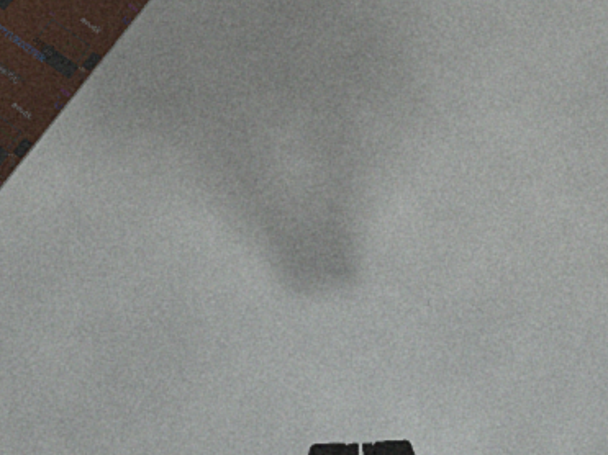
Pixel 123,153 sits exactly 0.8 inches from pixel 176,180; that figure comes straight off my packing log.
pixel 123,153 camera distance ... 7.5 inches
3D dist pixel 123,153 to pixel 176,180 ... 0.8 inches
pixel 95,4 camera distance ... 42.3 inches
